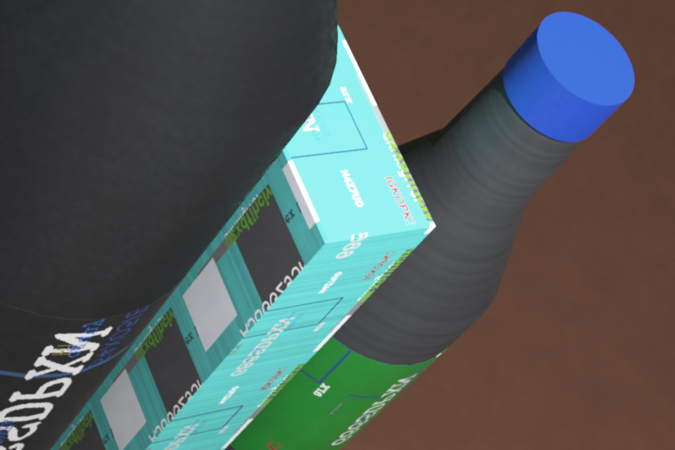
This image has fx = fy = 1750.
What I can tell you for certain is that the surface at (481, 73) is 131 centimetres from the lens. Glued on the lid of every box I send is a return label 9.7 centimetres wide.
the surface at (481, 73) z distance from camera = 131 centimetres
